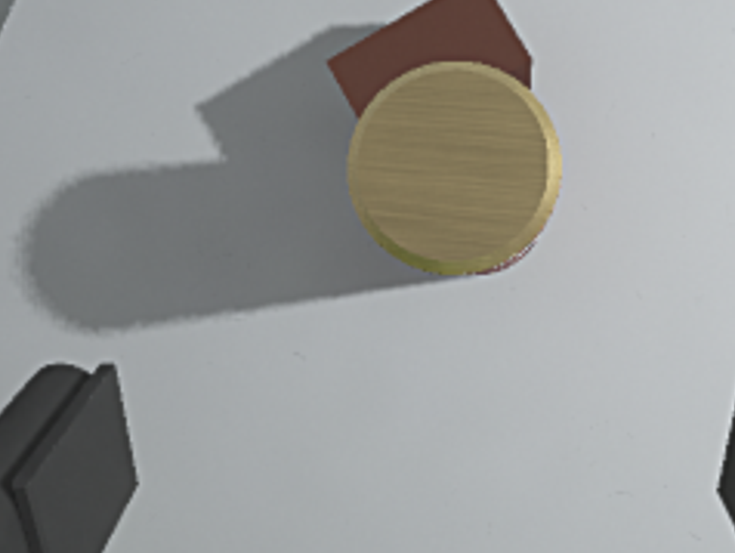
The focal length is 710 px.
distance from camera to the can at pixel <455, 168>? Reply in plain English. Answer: Somewhere near 0.208 m.
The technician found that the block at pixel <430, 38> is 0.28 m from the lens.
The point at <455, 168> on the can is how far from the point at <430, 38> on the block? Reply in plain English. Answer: I get 0.095 m.
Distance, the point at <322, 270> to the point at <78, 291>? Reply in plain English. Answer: 0.125 m
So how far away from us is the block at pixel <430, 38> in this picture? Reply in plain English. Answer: It's 0.28 m, as stated.
